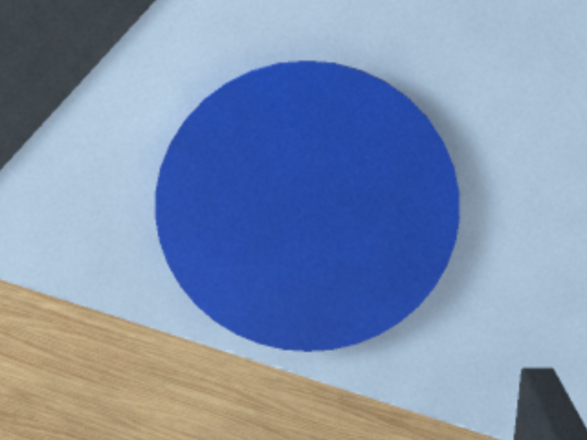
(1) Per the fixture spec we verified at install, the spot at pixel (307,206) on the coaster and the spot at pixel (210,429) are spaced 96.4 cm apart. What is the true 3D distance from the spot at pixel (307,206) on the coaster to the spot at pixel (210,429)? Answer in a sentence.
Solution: It's 96.4 cm, as stated.
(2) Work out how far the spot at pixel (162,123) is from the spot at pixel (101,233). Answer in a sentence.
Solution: I get 4.2 cm.
